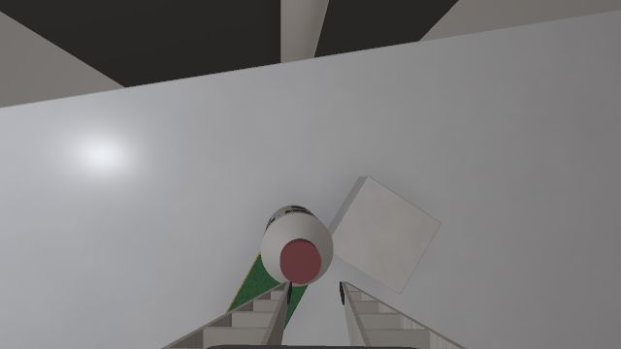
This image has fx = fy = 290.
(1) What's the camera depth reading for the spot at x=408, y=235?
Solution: Somewhere near 31.7 cm.
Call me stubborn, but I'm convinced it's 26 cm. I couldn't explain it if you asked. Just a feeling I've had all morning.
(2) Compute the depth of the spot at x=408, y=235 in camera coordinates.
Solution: Roughly 31.7 cm.
